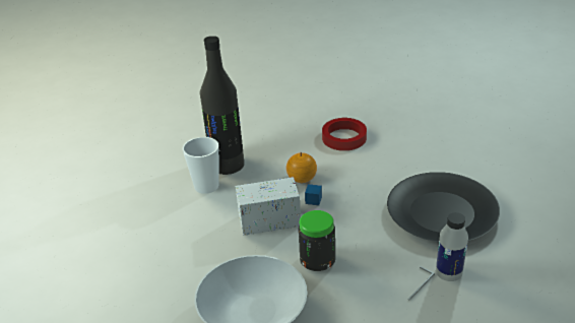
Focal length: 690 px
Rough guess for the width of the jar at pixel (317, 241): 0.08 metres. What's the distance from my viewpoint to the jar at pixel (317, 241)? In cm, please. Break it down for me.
True size ≈ 6.4 cm
Endpoints: (299, 240), (334, 240)
Size in the image = 334 − 299 = 35 px
Depth = focal length × true size / size in the image = 690 × 6.4 / 35 = 126.2 cm
